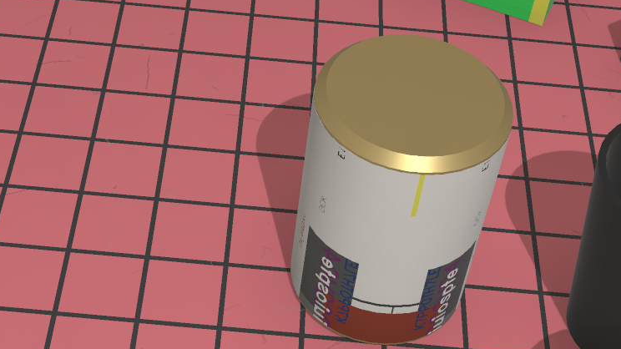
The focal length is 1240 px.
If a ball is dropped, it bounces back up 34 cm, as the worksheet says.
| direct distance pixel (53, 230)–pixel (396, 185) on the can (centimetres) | 17.4 |
